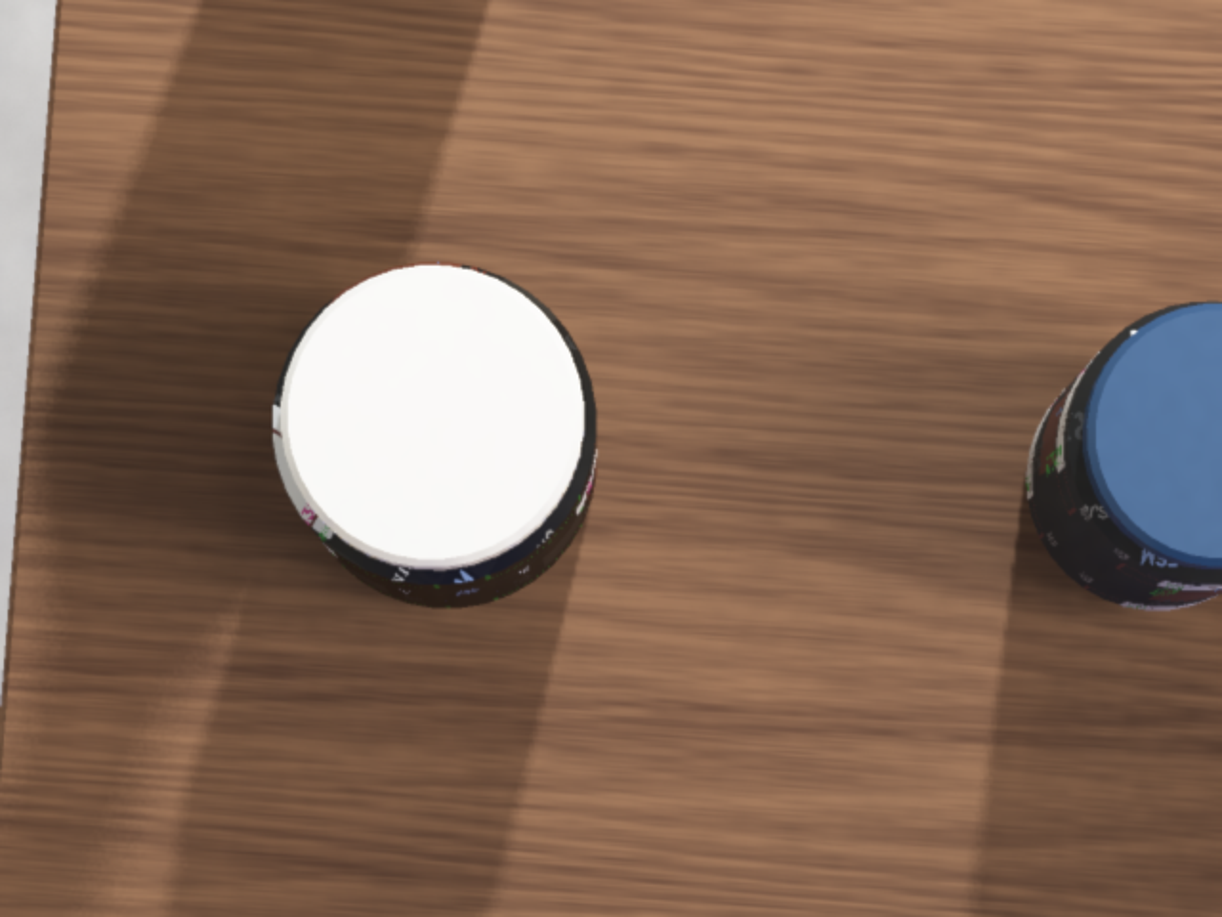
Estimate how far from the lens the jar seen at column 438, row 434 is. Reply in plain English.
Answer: About 118.8 cm from the camera.
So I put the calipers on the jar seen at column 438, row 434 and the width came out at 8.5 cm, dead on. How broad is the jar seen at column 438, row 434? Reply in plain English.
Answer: 8.5 cm
